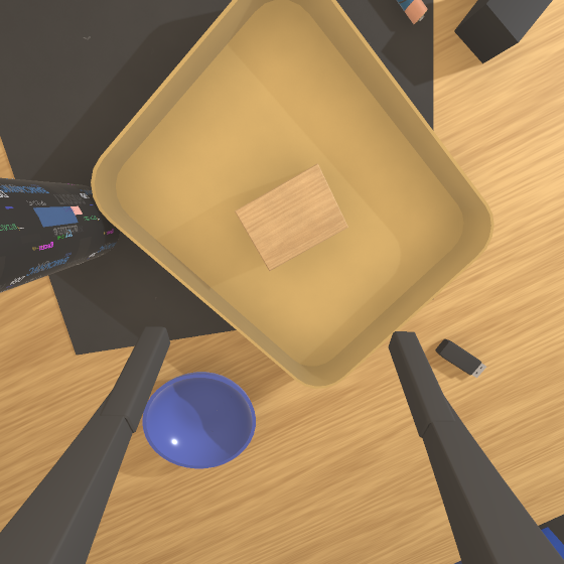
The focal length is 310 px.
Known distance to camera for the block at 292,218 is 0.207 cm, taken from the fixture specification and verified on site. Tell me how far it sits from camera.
About 0.207 meters, going by the photo. Is 0.207 cm a typo?
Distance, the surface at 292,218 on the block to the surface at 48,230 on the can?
0.134 meters
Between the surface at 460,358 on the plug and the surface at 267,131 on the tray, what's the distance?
0.254 meters
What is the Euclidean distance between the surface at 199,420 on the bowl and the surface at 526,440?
0.335 meters
